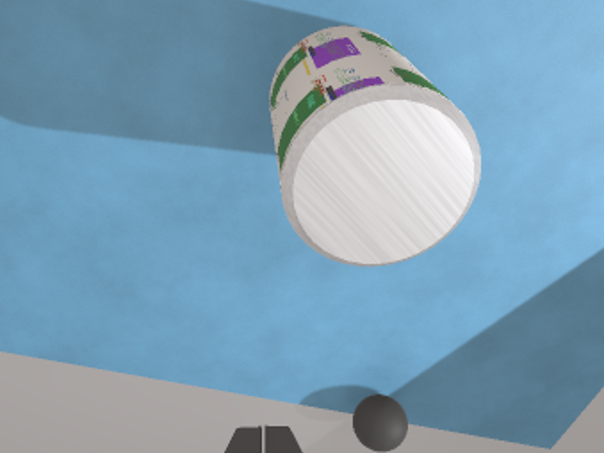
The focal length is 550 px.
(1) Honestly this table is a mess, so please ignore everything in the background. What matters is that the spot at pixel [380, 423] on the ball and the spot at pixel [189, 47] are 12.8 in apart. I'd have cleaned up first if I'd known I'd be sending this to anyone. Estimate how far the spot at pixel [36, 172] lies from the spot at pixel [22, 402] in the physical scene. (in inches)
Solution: around 9 in
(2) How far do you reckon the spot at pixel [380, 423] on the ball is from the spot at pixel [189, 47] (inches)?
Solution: 12.8 in
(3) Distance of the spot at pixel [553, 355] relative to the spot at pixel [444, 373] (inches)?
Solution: around 3.7 in
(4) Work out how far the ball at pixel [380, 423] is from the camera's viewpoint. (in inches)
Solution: around 17.8 in
